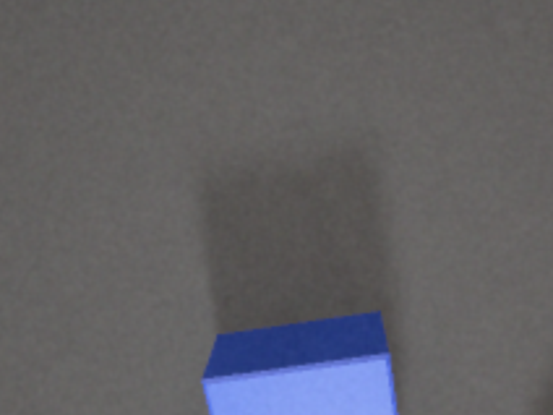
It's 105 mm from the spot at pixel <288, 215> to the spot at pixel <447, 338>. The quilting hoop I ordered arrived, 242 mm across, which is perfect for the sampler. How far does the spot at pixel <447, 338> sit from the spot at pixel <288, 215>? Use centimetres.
10.5 centimeters

